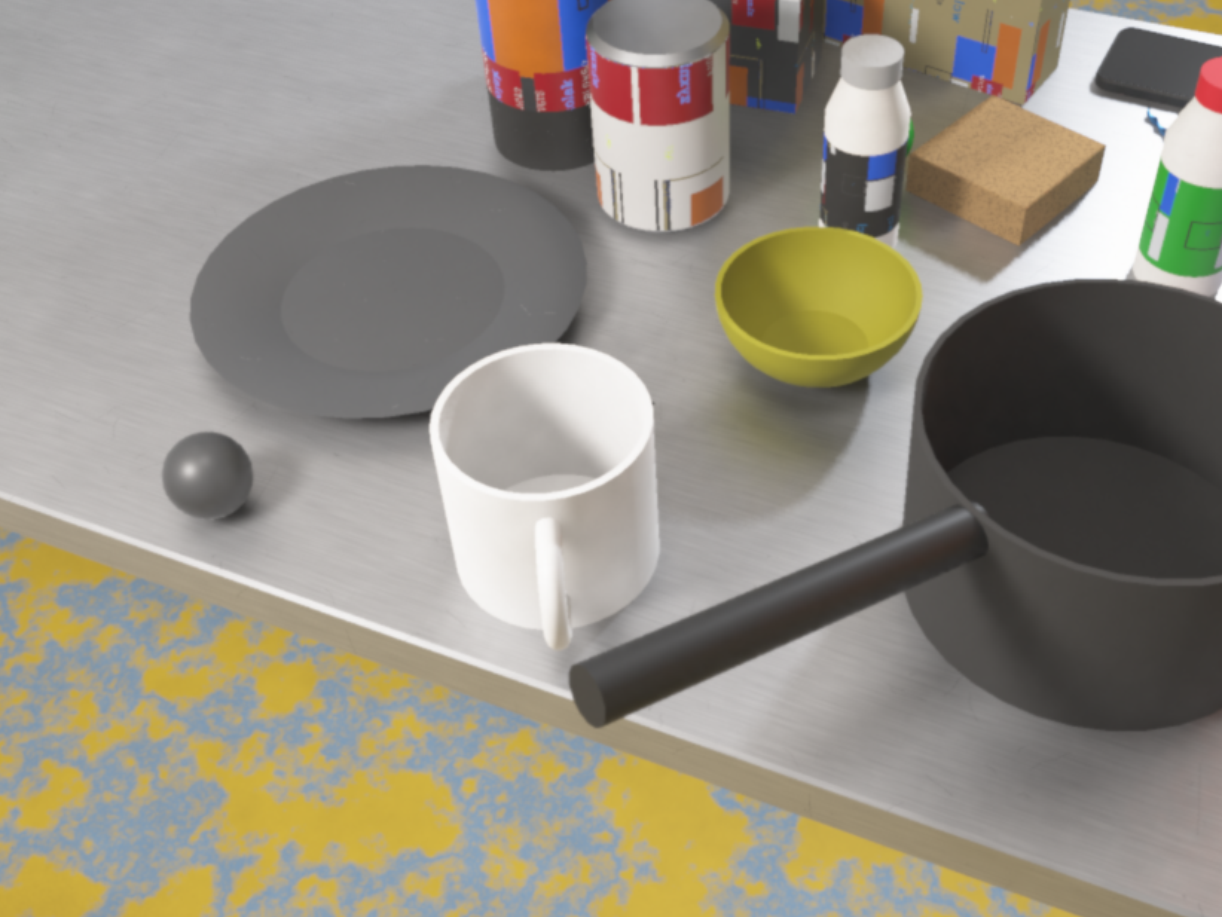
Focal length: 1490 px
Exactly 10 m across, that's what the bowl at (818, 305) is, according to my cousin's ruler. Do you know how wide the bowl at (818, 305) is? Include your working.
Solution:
10 m can't be right, so I'll go by the picture.
Distance from the camera ≈ 73.3 cm
Opposite edges: (717, 307), (920, 307)
Apparent size = 920 - 717 = 203 px
Physical size = distance from the camera · apparent size / focal length = 73.3 · 203 / 1490 = 10.0 cm
